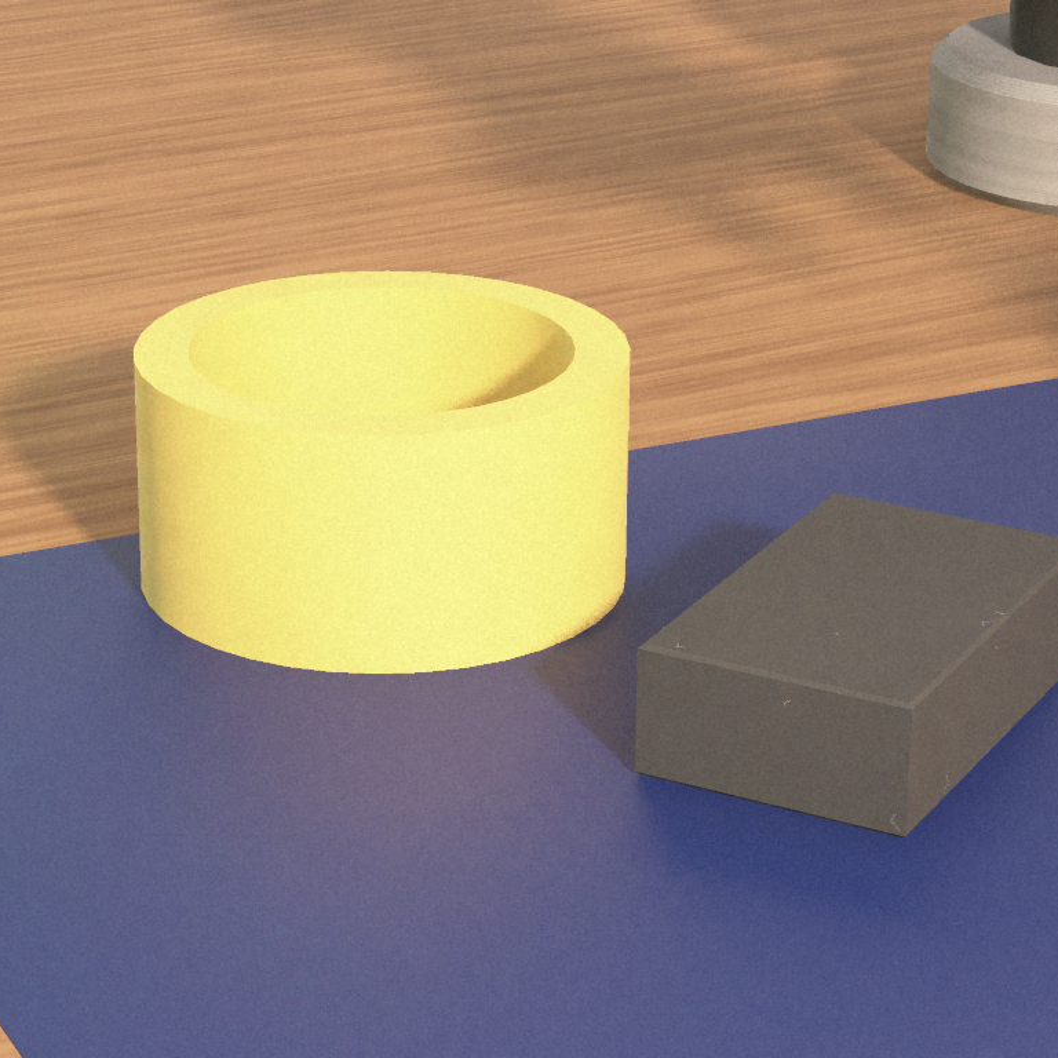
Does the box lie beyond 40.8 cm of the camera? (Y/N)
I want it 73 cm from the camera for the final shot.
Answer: Y
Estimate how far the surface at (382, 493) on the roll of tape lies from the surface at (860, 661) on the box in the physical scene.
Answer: 9.8 cm
